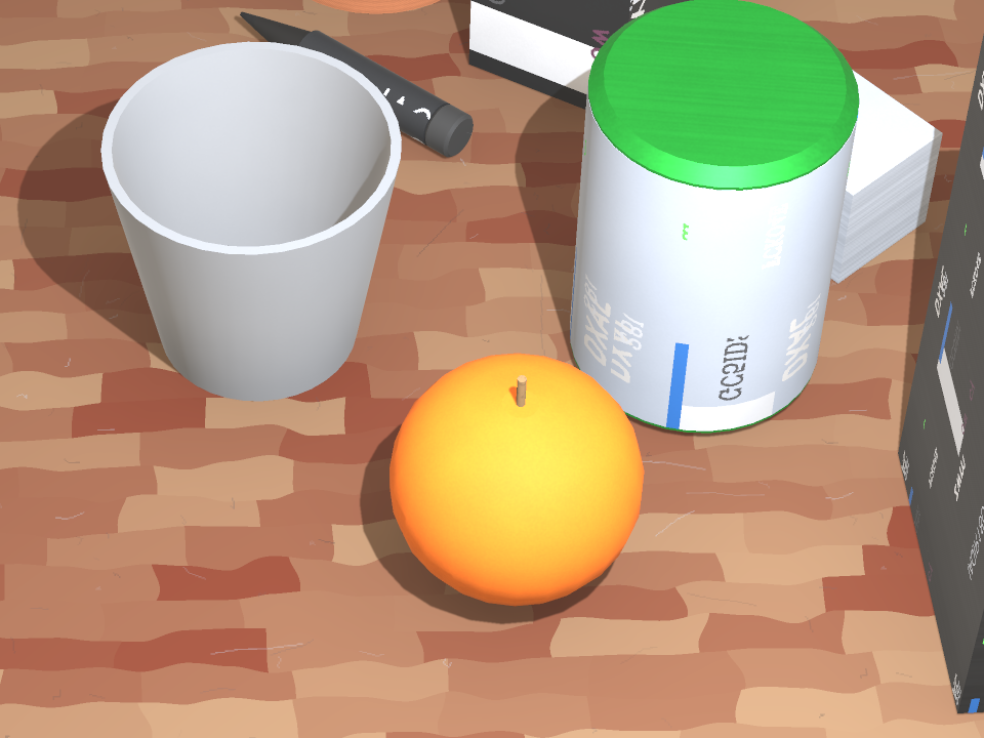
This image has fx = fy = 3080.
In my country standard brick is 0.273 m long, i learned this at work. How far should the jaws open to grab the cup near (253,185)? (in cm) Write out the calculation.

Depth ≈ 86.9 cm
Endpoints: (134, 260), (397, 171)
Apparent size = sqrt((397 - 134)^2 + (260 - 171)^2) = 278 px
Physical size = depth * apparent size / focal length = 86.9 * 278 / 3080 = 7.8 cm
